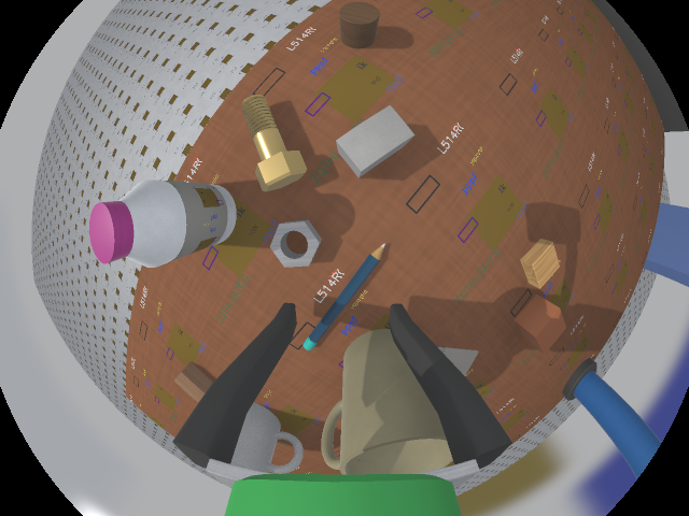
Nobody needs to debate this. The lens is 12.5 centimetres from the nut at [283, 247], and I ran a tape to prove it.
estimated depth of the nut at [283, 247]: 12.5 centimetres.
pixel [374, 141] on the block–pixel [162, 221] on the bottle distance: 9.6 centimetres.
